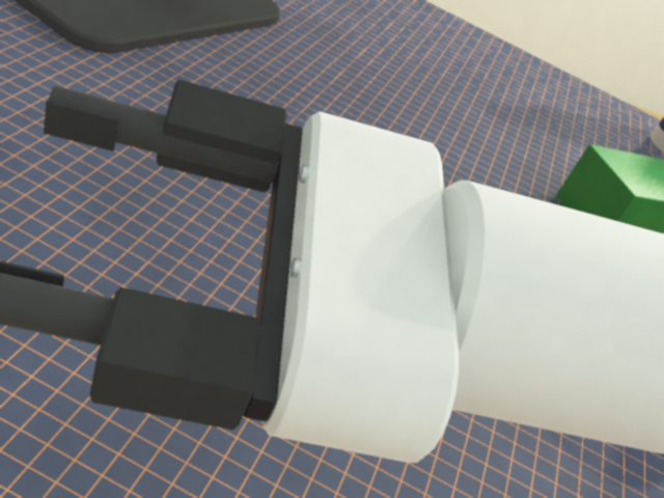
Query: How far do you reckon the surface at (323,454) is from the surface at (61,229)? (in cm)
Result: About 16.5 centimetres.
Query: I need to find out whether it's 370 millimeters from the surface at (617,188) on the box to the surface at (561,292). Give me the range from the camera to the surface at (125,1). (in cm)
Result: About 58.7 centimetres.
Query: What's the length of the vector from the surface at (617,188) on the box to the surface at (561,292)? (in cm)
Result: About 40.2 centimetres.
